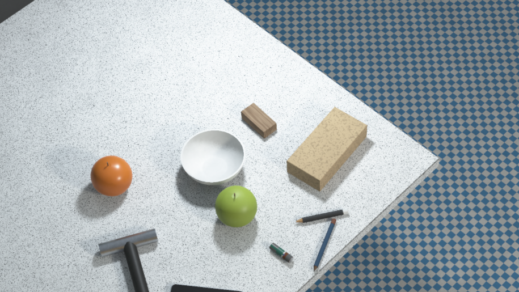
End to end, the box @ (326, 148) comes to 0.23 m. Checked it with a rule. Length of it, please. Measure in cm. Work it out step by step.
True size ~ 23.0 cm (from the question)
There's nothing to calculate: the length is 23.0 cm.
